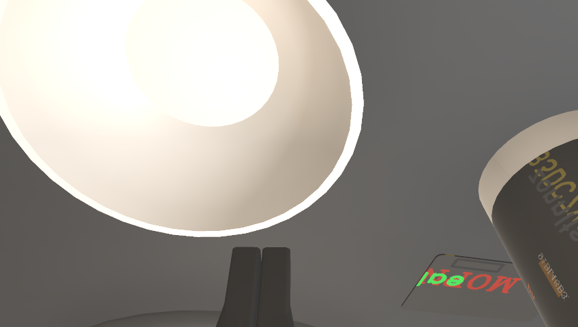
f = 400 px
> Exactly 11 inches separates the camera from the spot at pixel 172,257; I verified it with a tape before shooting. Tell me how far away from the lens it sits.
11 inches
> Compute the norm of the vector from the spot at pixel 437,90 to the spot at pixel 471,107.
0.8 inches
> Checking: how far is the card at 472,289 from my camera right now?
12 inches
